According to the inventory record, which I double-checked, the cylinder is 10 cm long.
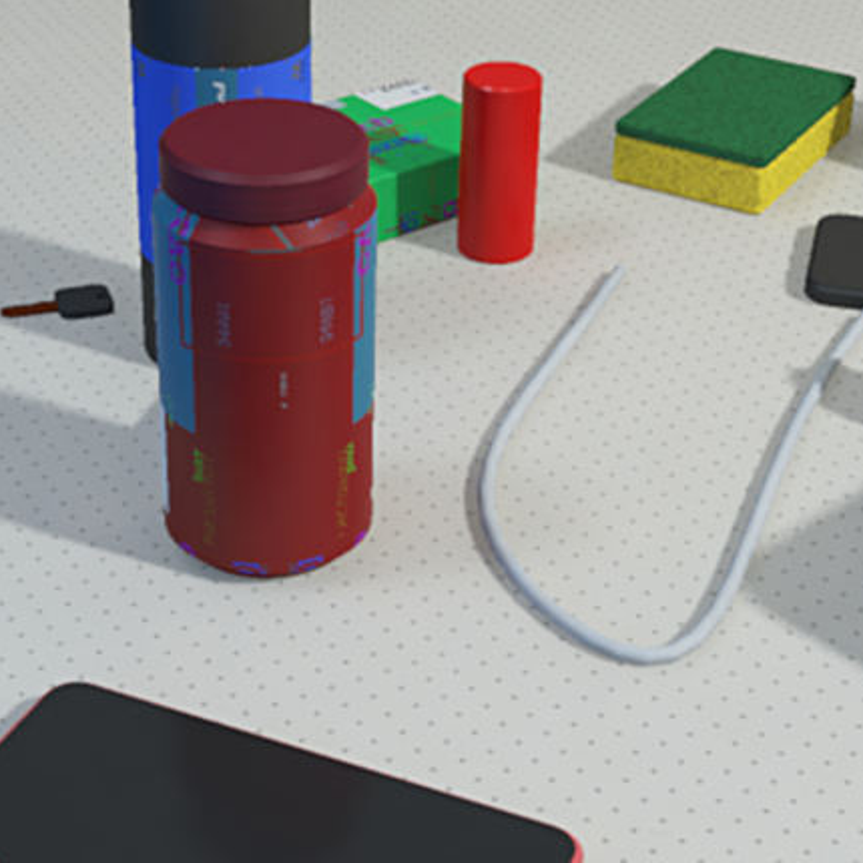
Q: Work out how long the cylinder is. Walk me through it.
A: Real size = 10.0 cm (as stated)
No estimate is needed, so the answer is 10.0 cm.
